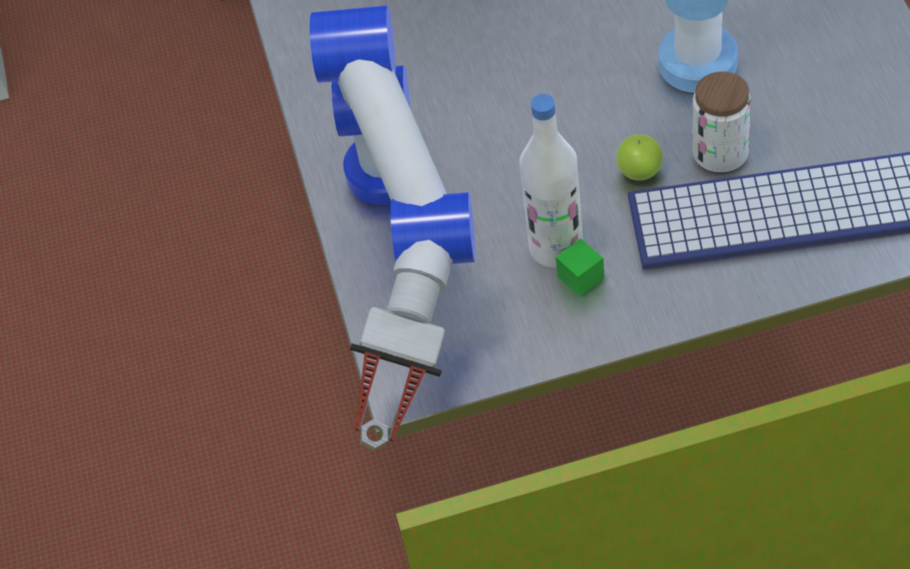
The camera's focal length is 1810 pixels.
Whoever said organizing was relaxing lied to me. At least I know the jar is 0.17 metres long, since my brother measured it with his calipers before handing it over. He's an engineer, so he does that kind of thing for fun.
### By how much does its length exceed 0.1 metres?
0.07 metres

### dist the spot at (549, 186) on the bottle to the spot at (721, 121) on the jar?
0.33 metres

